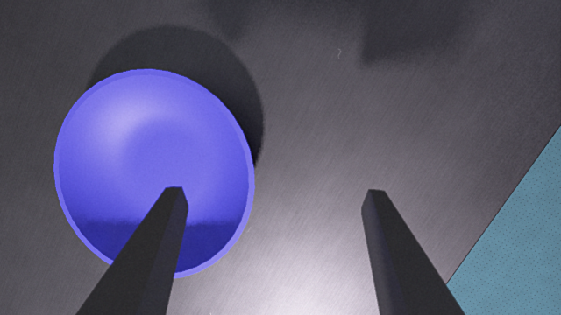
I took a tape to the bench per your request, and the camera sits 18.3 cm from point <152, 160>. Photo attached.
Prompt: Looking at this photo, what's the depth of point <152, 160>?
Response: Depth: 18.3 cm.

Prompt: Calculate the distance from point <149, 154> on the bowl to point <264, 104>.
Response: Straight line: 7.8 cm.

